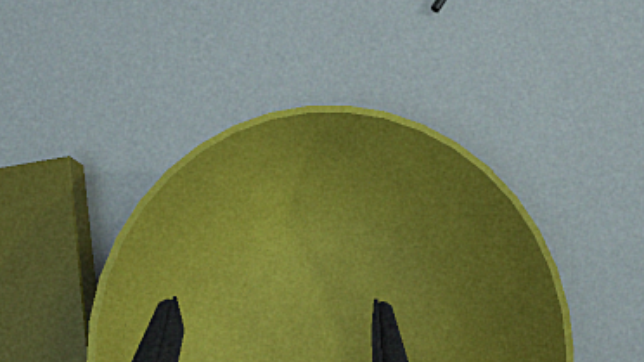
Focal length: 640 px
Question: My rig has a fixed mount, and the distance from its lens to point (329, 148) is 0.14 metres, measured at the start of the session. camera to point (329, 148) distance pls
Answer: 0.14 metres

